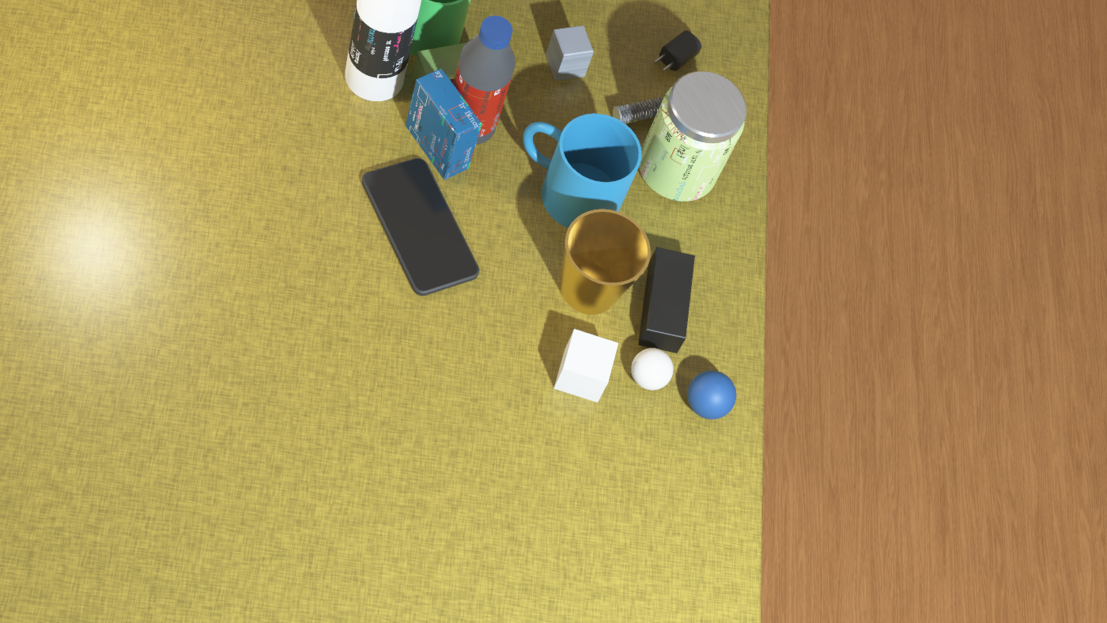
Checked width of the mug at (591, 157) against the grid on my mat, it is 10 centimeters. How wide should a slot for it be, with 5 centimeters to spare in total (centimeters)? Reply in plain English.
Going by the figure you gave, it's 15 centimeters.

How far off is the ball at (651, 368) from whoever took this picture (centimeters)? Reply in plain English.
The range from the camera to the ball at (651, 368) is 173 centimeters.

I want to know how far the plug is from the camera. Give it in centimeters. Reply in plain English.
Measured from the camera, the plug is 193 centimeters away.

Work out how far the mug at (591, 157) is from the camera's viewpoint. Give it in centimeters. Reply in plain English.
The distance from the camera to the mug at (591, 157) is 185 centimeters.

